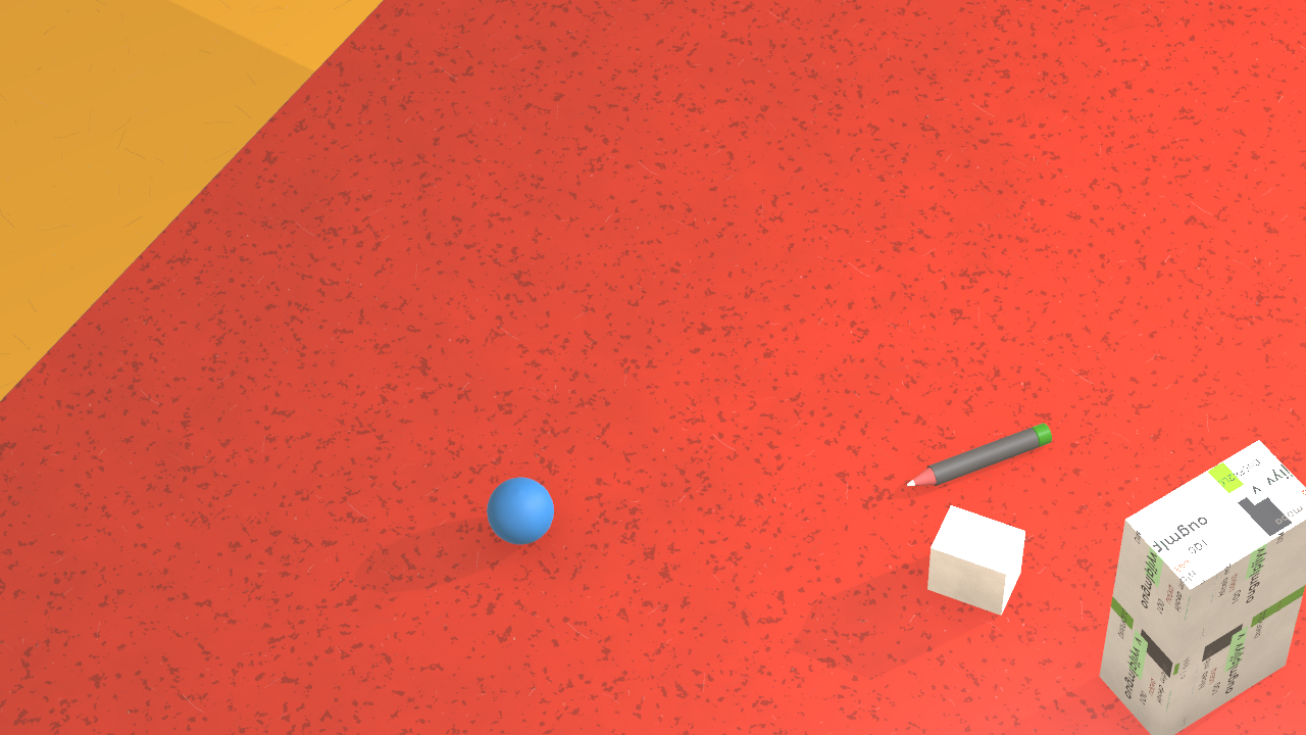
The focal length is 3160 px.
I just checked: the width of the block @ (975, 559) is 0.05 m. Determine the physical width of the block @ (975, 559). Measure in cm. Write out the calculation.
Real size = 5.0 cm (your figure)
So the width is 5.0 cm.
